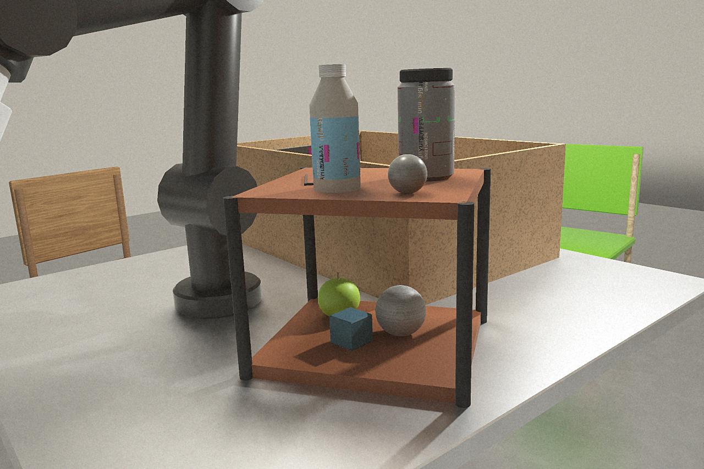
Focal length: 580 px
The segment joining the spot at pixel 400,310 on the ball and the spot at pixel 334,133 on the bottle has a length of 24 cm.
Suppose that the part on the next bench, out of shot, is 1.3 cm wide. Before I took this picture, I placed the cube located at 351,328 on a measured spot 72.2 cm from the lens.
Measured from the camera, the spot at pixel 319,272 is 108.2 cm away.
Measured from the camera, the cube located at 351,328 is 72.2 cm away.
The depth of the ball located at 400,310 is 73.4 cm.
